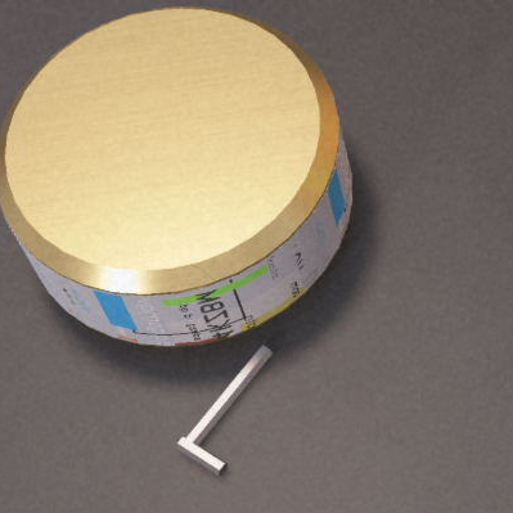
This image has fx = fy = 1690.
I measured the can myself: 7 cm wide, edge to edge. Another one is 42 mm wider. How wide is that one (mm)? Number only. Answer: 112
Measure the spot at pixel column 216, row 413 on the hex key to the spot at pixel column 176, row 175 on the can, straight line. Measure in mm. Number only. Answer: 49
